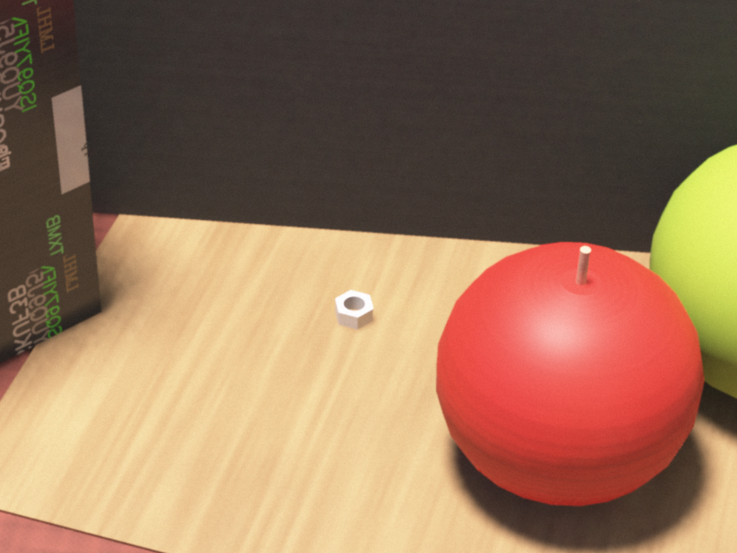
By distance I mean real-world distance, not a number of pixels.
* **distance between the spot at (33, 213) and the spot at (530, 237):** 14.9 centimeters.
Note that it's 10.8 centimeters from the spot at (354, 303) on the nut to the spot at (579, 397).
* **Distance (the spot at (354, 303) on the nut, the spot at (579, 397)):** 10.8 centimeters.
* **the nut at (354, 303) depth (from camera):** 52.7 centimeters.
